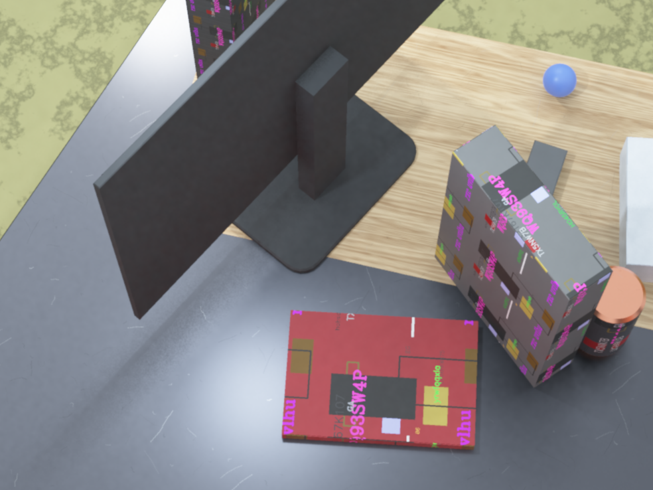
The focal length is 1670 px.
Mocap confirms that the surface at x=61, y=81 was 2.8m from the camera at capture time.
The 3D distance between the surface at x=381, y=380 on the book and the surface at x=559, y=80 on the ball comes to 0.42m.
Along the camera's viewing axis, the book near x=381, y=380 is 1.87m out.
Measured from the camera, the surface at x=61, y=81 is 2.8m away.
